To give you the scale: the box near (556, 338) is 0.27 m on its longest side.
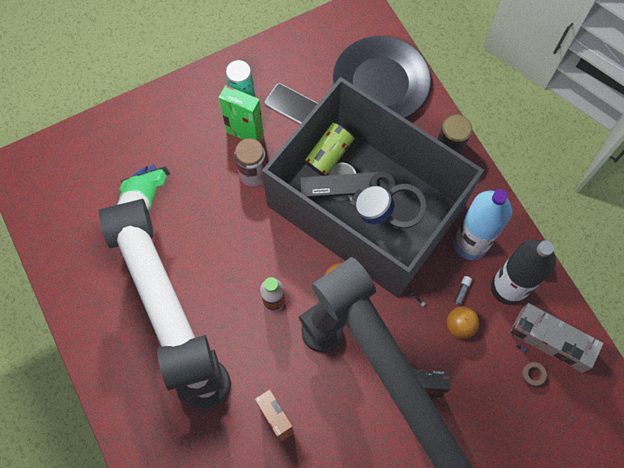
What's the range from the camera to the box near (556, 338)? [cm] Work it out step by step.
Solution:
True span ≈ 27.0 cm (from the question)
Endpoints: (517, 317), (595, 359)
Apparent span = sqrt((595 - 517)^2 + (359 - 317)^2) = 89 px
Focal length ≈ 770 px
Distance = focal length * true span / apparent span = 770 * 27.0 / 89 = 233.6 cm
